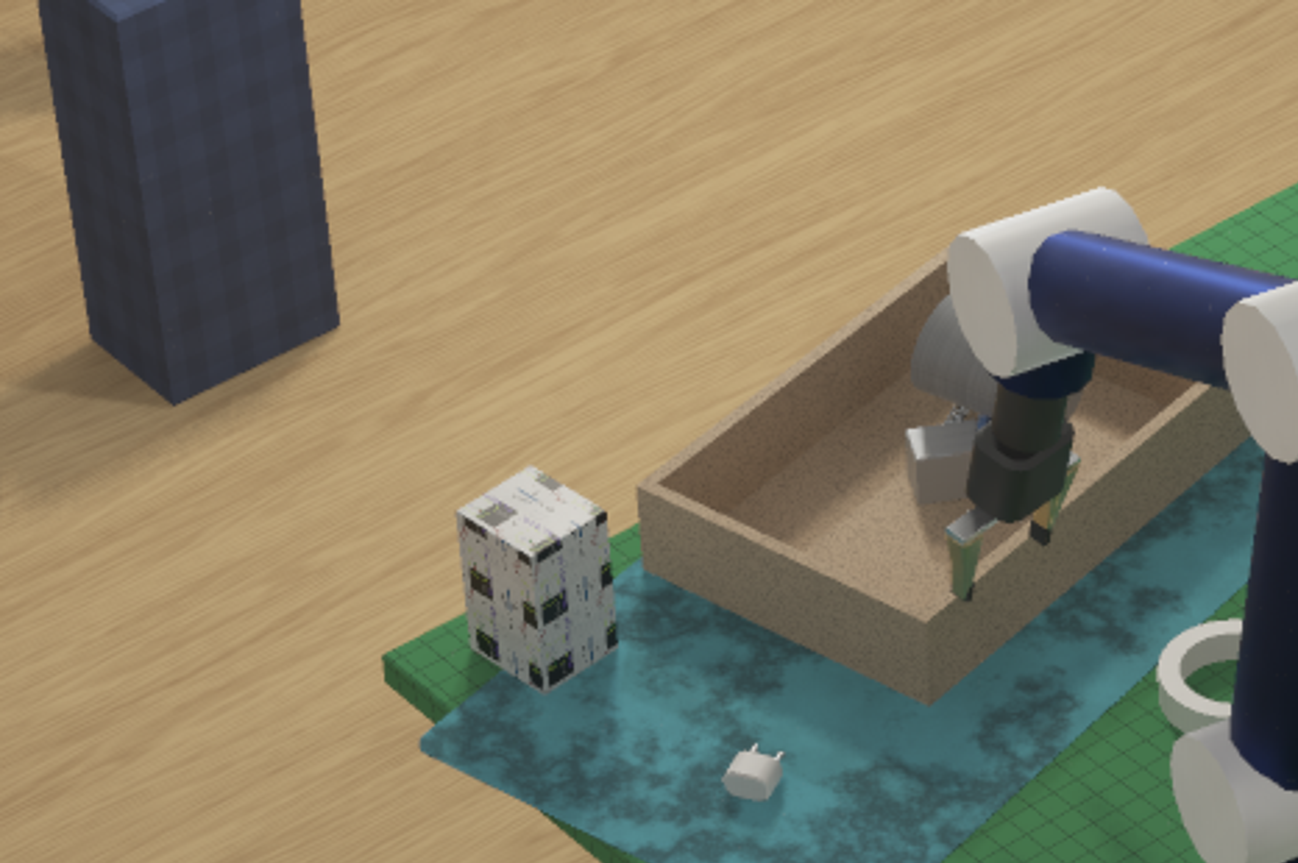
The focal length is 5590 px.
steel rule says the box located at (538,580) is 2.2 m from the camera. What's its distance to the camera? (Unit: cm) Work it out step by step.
Depth = 220.0 cm (as stated)
There's nothing to calculate: the depth is 220.0 cm.
